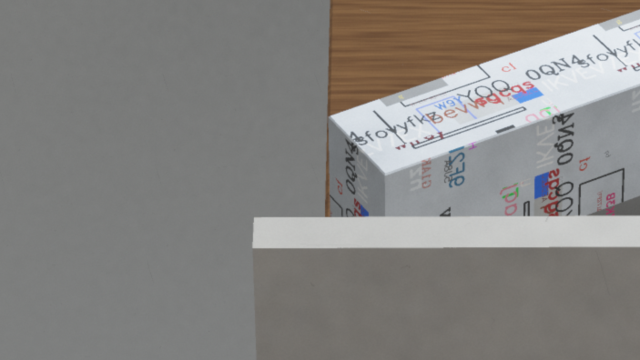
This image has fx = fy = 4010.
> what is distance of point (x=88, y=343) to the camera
3.69 m
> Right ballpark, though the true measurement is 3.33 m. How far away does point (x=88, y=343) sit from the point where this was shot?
3.33 m
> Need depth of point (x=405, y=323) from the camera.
1.45 m
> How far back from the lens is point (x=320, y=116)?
3.58 m
